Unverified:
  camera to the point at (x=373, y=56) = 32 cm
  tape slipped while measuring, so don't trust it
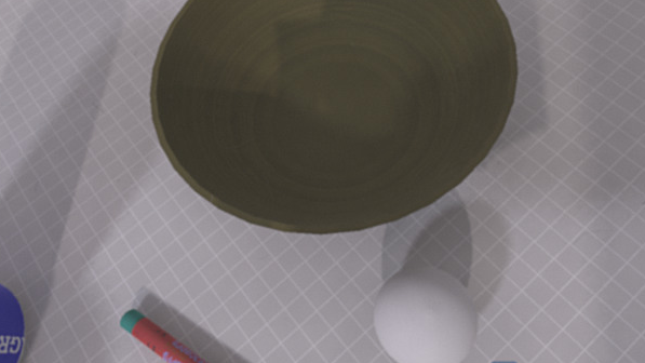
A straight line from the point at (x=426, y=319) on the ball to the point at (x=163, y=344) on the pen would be 11.5 cm long.
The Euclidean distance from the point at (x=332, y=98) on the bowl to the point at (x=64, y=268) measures 16.4 cm.
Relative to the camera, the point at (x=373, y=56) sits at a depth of 23.8 cm.
